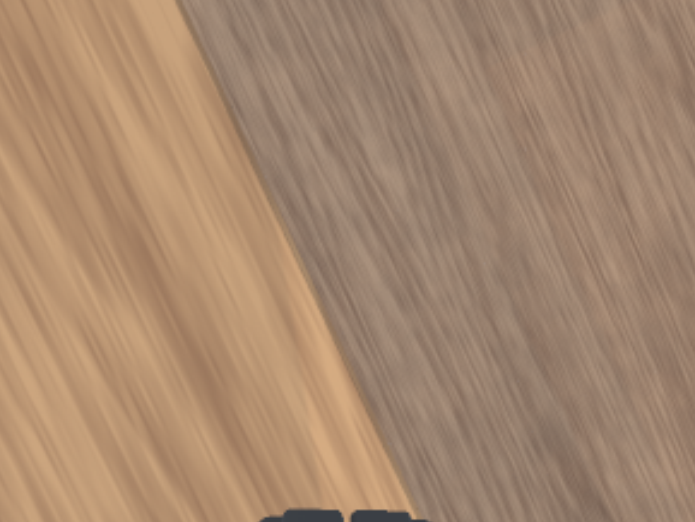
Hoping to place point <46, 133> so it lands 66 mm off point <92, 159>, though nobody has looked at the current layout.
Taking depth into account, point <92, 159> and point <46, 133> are 14 mm apart.
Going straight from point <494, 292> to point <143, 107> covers 831 mm.
